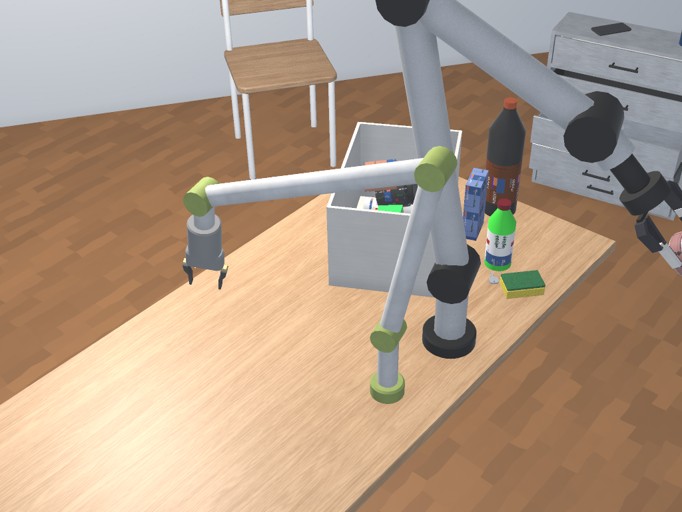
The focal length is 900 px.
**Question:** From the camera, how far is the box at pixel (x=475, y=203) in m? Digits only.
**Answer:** 2.16

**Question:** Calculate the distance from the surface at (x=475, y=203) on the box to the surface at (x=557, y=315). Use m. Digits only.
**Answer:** 1.33

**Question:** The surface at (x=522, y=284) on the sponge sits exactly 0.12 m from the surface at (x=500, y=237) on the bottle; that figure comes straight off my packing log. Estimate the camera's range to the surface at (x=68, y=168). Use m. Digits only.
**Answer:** 4.27

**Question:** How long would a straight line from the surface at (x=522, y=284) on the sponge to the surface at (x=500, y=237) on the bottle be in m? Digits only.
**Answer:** 0.12

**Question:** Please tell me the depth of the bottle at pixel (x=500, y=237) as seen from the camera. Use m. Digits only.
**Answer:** 2.1

